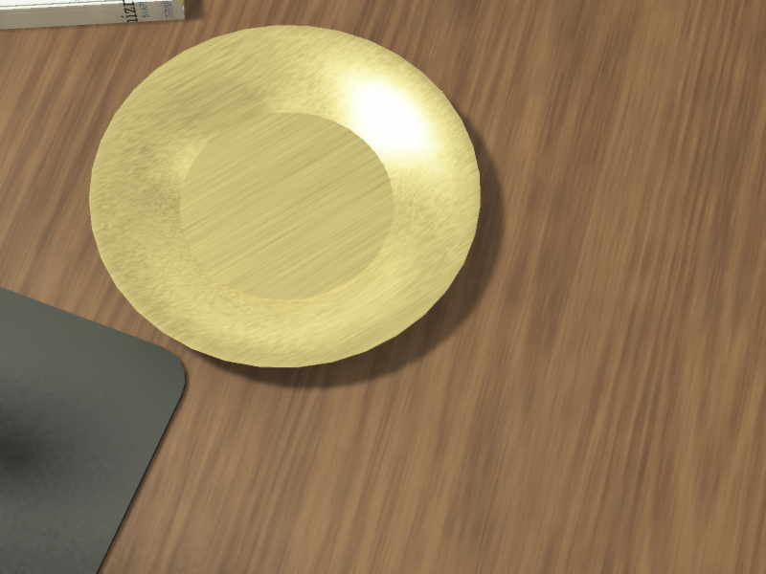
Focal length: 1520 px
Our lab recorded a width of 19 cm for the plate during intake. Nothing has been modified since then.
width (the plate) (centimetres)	19
